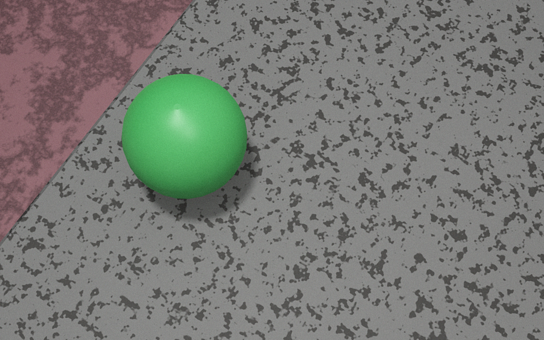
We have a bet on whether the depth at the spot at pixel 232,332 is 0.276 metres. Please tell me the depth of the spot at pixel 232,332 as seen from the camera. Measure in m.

About 0.225 metres

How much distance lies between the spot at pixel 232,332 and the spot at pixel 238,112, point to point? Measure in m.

About 0.069 metres

